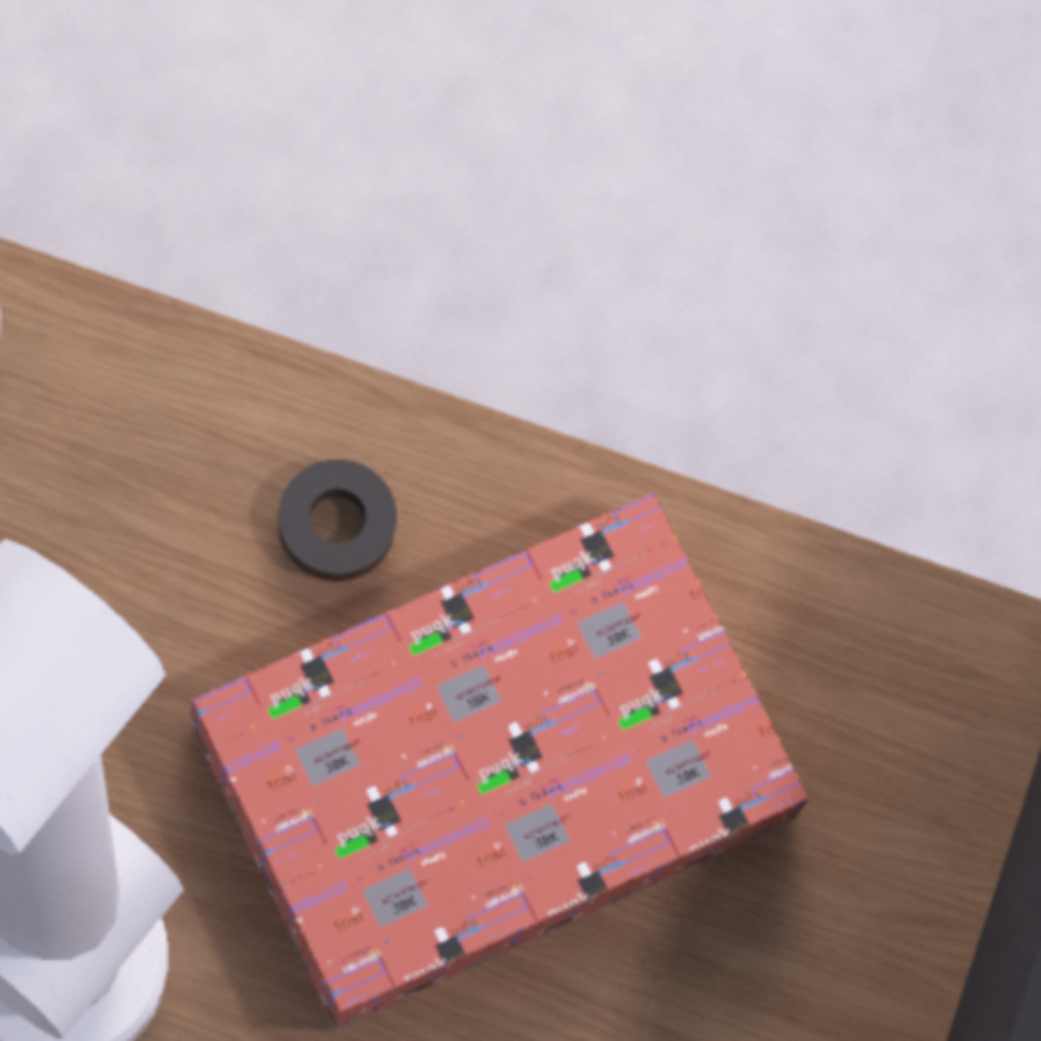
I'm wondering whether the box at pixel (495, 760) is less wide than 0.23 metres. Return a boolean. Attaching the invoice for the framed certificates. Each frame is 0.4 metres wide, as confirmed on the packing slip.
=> true
